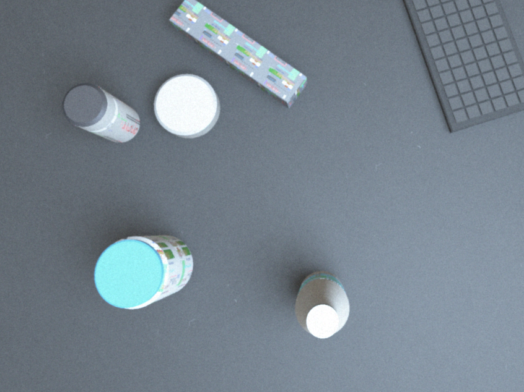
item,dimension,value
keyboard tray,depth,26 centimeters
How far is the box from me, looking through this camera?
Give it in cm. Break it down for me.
Actual span ≈ 4.8 cm
Opposite edges: (228, 65), (248, 36)
Span in the image = √((248 − 228)² + (65 − 36)²) = 35 px
Focal length ≈ 580 px
Depth = focal length × actual span ÷ span in the image = 580 × 4.8 ÷ 35 = 79.5 cm
